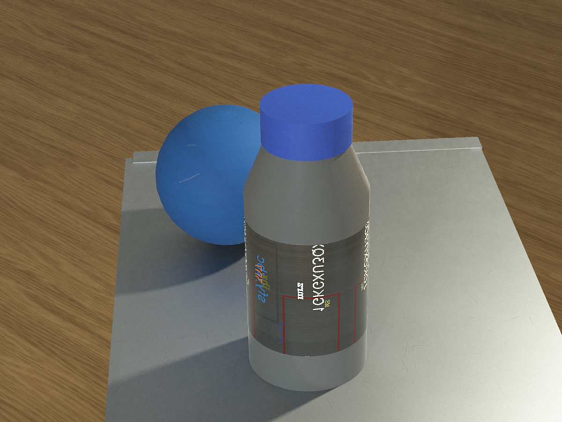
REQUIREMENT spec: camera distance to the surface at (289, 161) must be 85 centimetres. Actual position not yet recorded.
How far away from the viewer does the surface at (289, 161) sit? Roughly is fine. ~41 centimetres
